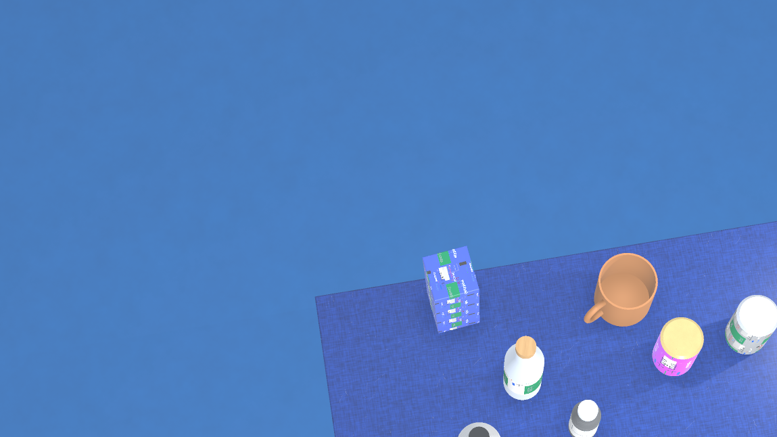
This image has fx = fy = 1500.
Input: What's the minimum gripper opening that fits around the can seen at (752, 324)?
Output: 0.06 m
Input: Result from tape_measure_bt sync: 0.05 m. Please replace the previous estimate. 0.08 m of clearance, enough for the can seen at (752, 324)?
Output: Yes
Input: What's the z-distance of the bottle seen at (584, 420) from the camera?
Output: 1.75 m
